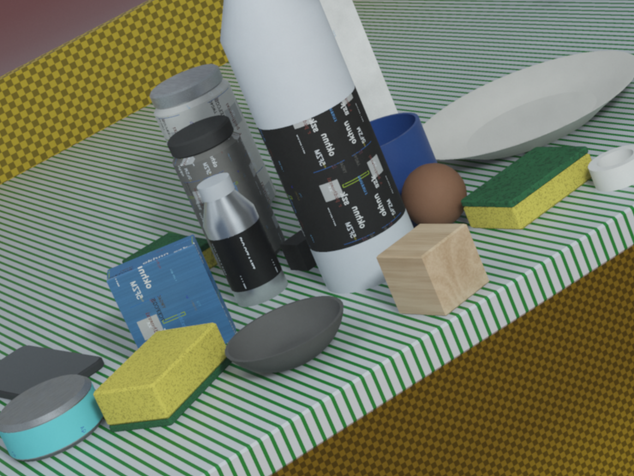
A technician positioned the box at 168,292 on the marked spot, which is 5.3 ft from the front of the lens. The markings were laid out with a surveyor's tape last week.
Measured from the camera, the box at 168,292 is 5.3 ft away.
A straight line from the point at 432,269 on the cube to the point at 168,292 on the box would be 0.8 ft long.
